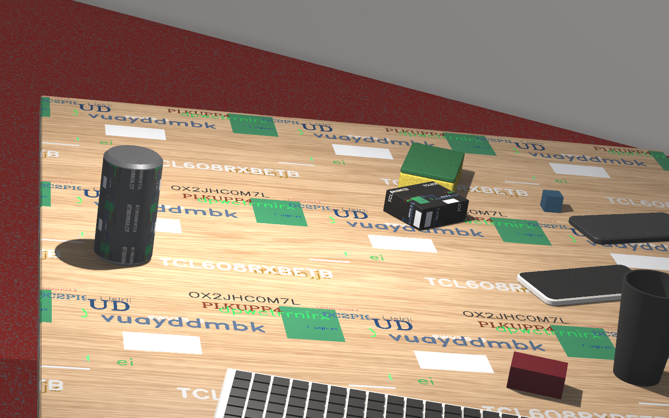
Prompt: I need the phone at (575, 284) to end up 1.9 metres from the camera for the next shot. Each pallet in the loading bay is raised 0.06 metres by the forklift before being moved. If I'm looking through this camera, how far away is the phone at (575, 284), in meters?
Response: 2.18

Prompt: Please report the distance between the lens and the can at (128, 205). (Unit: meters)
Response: 2.04

